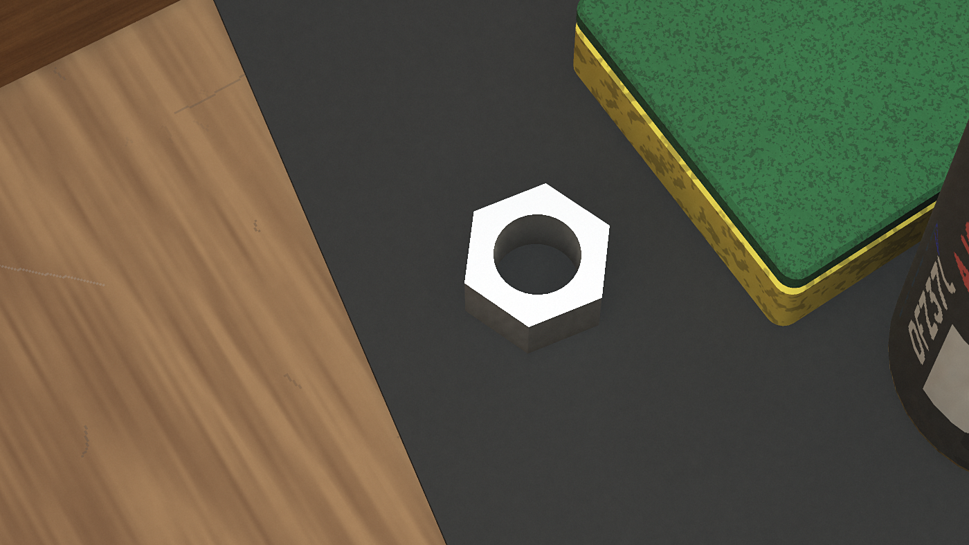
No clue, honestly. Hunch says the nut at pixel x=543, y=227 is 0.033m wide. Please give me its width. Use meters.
0.026m
